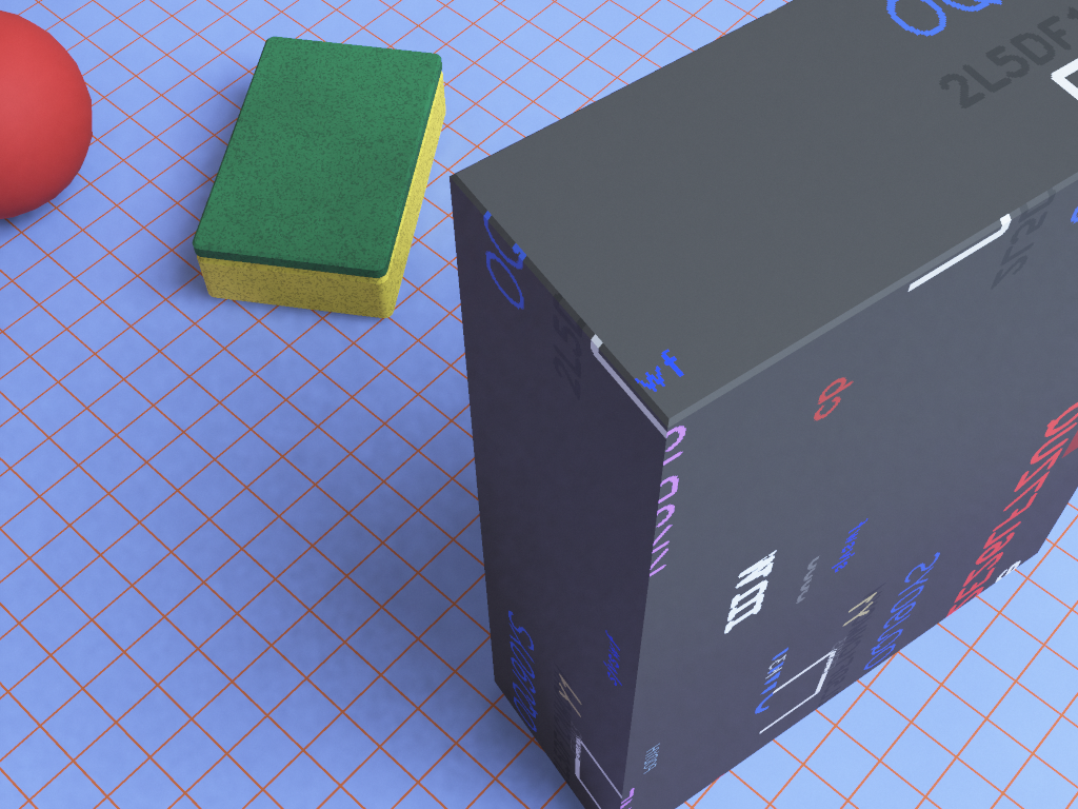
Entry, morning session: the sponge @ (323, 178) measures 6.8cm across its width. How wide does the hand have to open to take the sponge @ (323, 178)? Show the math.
Actual size ~ 6.8 cm, as given
So the width is 6.8 cm.
